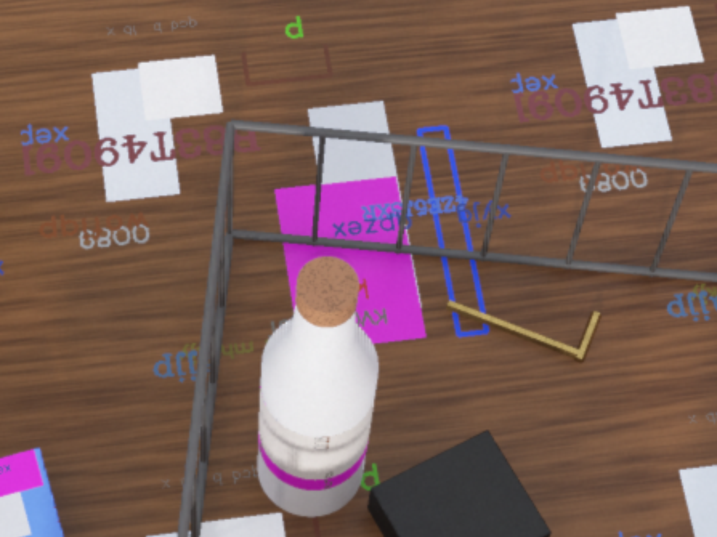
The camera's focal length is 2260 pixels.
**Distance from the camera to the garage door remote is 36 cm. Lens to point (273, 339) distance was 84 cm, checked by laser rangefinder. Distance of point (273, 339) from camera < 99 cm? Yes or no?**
Yes.

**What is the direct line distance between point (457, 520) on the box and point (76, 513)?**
16 cm

